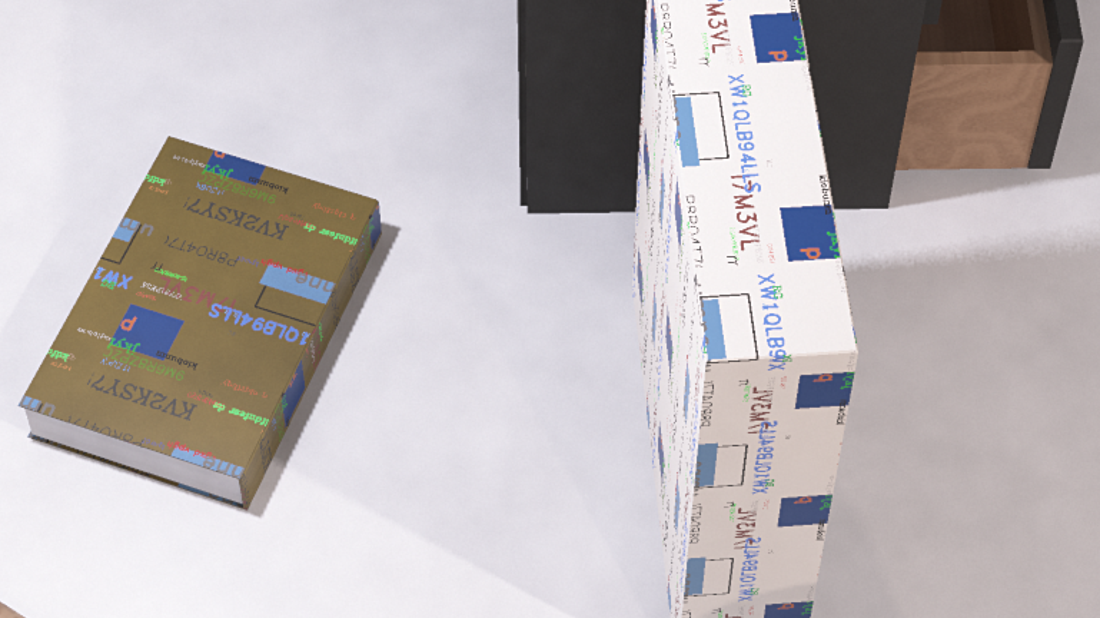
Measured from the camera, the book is 1.34 m away.
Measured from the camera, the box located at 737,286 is 1.06 m away.
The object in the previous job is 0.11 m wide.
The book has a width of 0.12 m.
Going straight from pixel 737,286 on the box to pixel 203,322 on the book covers 0.37 m.
